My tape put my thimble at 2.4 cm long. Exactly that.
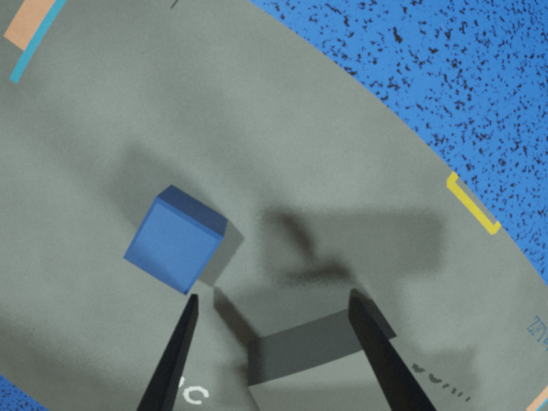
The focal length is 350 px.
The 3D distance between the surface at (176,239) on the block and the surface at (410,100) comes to 10 cm.
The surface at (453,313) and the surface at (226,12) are 16.3 cm apart.
